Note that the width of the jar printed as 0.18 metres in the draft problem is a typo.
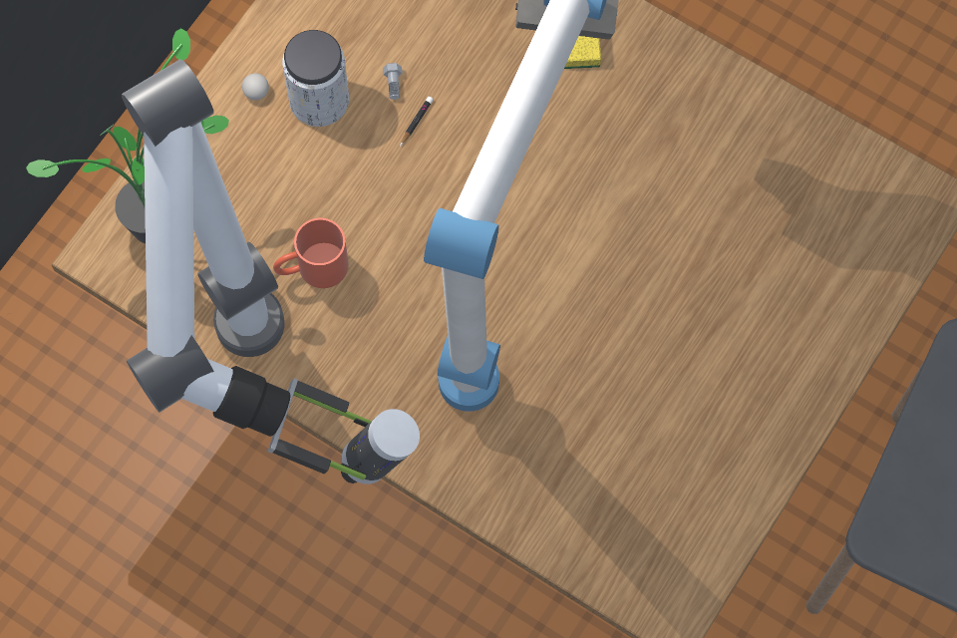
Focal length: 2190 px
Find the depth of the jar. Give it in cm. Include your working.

Real span ≈ 8.6 cm
Edge pixels: (287, 81), (346, 74)
Apparent span = √((346 - 287)² + (81 - 74)²) = 59 px
Depth = focal length · real span / apparent span = 2190 · 8.6 / 59 = 319.2 cm
